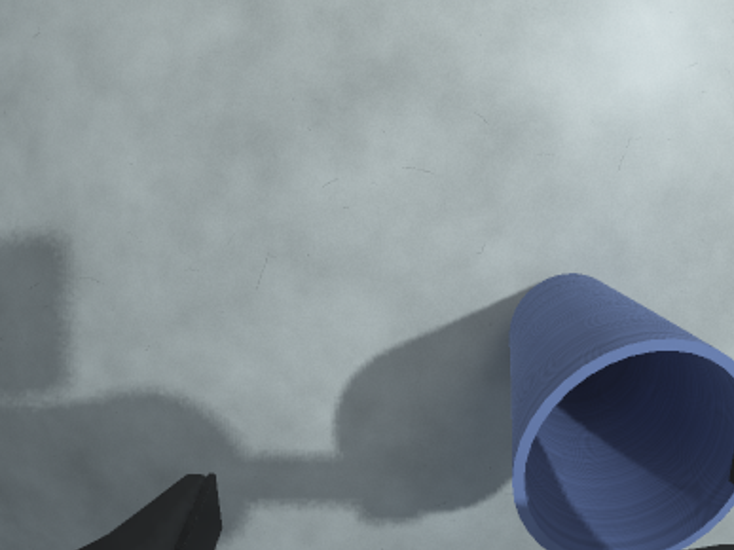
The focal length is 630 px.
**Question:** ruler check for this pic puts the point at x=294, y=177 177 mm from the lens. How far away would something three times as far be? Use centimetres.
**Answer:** 53.1 centimetres

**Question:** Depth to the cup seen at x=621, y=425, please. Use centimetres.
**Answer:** roughly 15.3 centimetres

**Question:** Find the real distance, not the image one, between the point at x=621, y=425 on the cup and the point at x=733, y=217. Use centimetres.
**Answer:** roughly 7.2 centimetres

